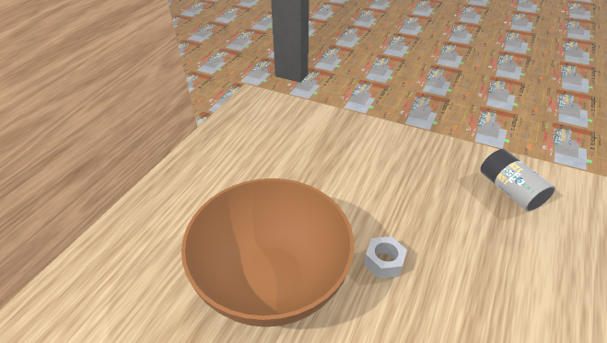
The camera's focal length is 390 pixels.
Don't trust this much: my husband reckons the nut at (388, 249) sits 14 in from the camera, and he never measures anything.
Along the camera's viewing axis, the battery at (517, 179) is 15.8 in out.
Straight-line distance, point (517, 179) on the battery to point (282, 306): 10.3 in.
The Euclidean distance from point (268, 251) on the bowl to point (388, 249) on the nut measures 4.3 in.
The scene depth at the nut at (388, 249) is 14.3 in.
